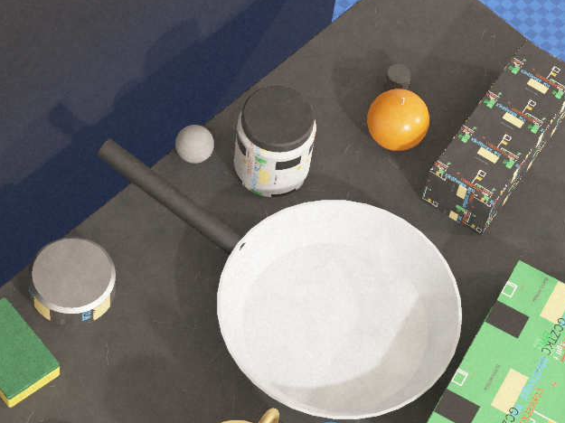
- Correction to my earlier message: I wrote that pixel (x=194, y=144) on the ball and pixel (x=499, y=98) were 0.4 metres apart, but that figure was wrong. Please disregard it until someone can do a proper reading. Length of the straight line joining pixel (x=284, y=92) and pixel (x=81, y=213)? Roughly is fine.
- roughly 0.4 metres
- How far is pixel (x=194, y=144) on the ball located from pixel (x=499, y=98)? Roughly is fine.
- roughly 0.3 metres
